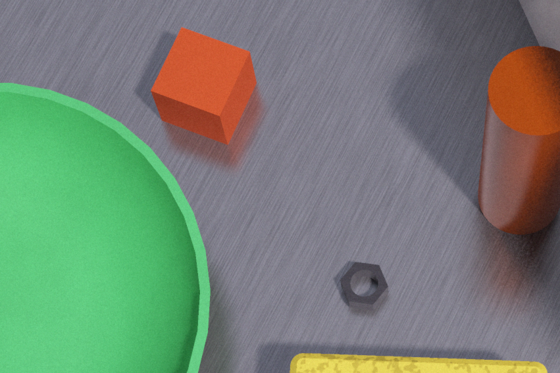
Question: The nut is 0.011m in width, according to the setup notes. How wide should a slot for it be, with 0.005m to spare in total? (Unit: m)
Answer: That comes to 0.016m.

